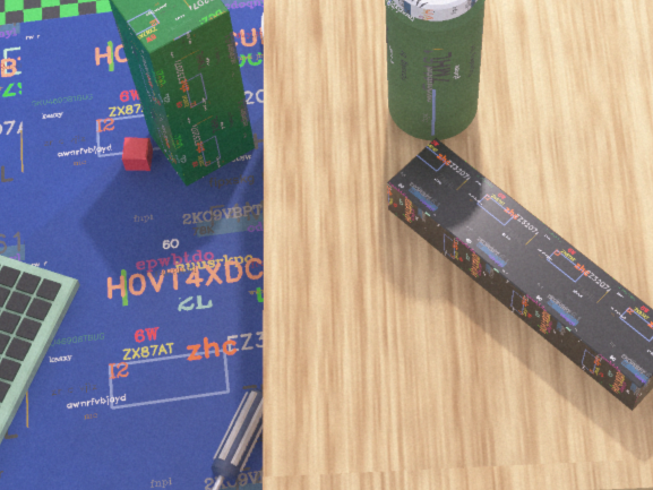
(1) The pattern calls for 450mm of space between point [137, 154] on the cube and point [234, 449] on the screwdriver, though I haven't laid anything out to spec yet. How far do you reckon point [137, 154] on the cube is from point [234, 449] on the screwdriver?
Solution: Estimated: 288mm.
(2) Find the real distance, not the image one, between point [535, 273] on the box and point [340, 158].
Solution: My estimate is 165mm.
